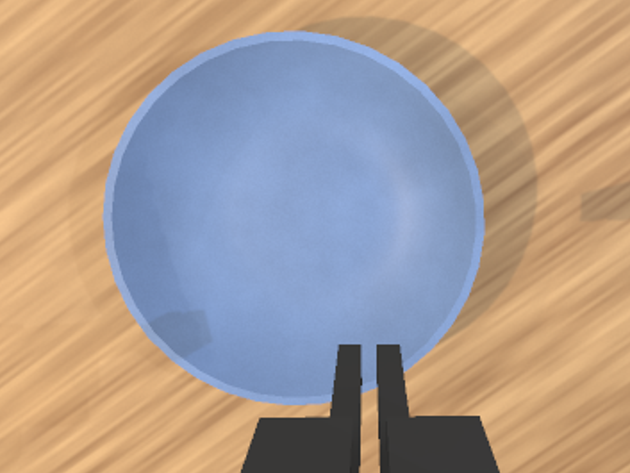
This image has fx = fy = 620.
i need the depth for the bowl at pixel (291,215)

About 0.241 meters.

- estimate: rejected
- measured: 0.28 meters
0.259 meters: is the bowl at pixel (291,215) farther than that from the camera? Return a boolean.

True

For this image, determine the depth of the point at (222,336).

The camera is 0.281 meters from the point at (222,336).

